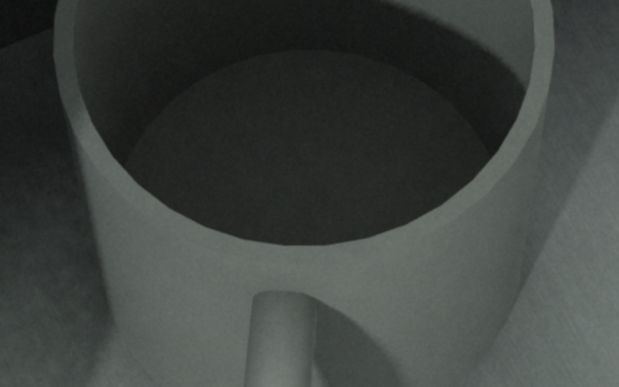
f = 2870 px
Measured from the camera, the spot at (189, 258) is 17 inches away.
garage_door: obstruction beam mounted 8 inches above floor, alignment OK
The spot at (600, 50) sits 21 inches from the camera.
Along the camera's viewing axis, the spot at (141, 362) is 20 inches out.
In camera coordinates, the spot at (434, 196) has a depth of 20 inches.
